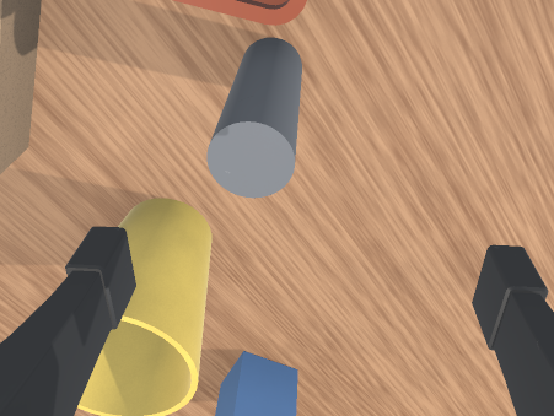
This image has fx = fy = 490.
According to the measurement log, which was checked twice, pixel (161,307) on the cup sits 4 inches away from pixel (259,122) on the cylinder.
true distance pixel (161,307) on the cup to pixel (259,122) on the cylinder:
4 inches
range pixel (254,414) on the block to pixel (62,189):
7.3 inches
